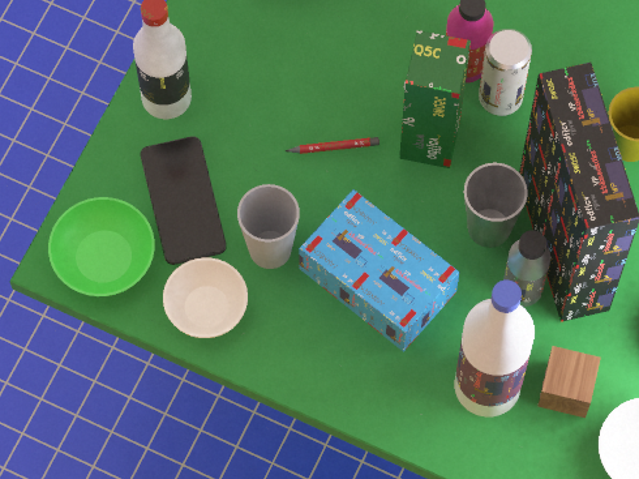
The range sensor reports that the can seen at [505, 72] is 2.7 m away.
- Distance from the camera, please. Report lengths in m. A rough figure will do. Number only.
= 2.7
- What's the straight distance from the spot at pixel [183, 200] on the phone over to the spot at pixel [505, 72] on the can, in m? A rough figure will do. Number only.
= 0.4
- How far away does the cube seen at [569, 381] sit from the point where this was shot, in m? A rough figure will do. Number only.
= 2.6
